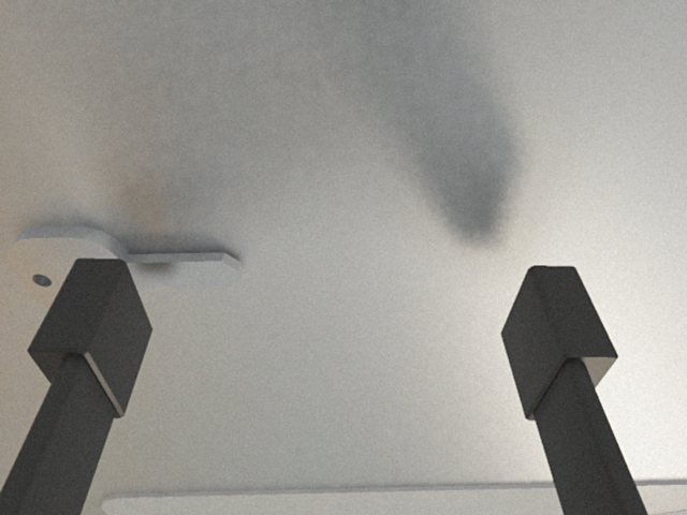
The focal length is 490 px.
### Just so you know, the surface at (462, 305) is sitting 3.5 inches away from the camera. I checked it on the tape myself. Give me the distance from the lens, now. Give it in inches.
3.5

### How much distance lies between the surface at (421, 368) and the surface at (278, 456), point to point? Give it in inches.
2.1

